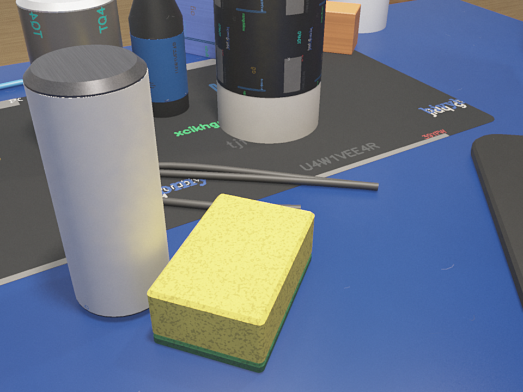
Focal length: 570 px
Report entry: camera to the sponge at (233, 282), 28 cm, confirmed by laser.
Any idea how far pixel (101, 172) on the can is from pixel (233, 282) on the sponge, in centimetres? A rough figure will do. 8 cm
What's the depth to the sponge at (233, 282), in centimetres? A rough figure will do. 28 cm
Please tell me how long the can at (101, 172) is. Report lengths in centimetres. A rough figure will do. 14 cm
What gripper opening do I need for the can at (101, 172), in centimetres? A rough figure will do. 5 cm
